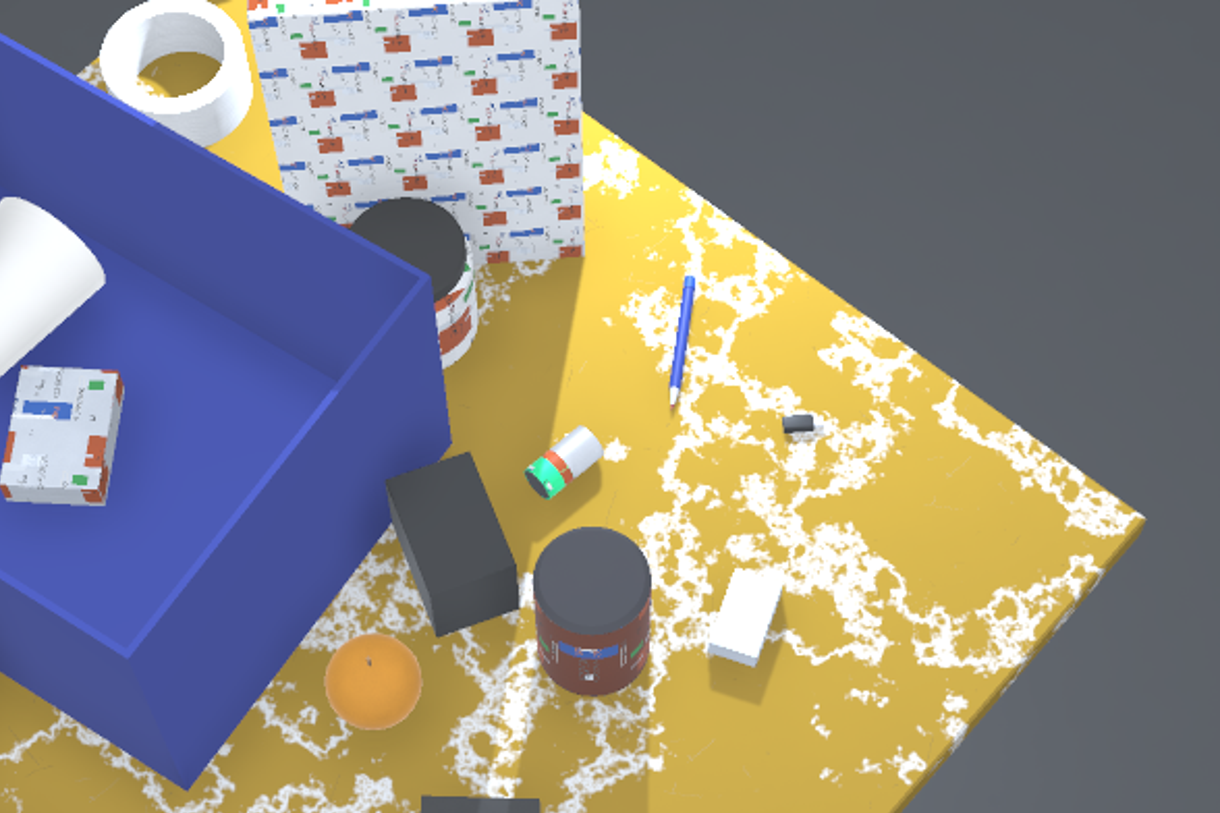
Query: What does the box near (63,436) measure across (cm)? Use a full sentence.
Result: The span of the box near (63,436) from edge to edge is 7 cm.
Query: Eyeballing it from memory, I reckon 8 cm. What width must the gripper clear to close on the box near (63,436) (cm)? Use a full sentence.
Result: The physical width of the box near (63,436) comes out to 7 cm.
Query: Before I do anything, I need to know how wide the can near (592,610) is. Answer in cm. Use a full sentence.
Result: Edge to edge, the can near (592,610) spans 7 cm.
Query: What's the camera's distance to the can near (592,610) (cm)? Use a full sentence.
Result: Seen from the camera, the can near (592,610) lies at a depth of 156 cm.
